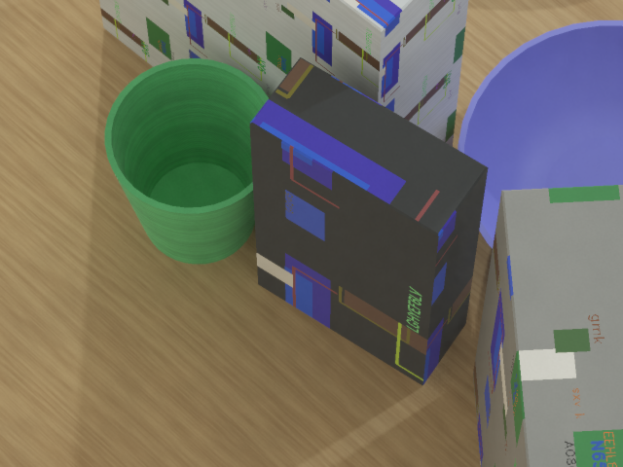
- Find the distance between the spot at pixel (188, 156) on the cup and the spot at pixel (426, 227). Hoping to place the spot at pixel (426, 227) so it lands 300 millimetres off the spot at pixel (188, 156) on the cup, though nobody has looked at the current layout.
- 221 millimetres
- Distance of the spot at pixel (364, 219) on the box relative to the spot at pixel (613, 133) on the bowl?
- 217 millimetres
